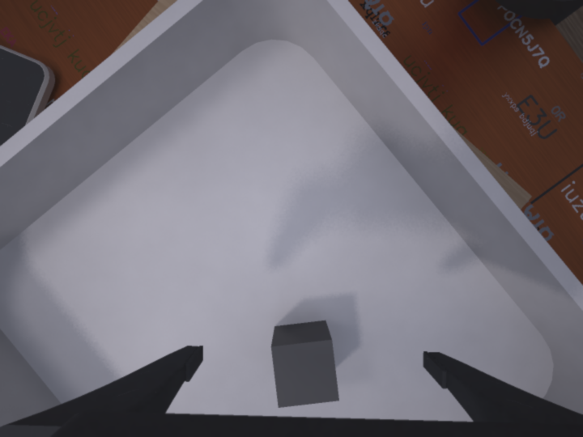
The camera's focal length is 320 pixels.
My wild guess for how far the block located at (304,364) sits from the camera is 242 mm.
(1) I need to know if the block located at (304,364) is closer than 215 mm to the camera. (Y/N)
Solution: Y
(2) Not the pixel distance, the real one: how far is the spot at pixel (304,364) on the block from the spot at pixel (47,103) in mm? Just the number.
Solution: 233
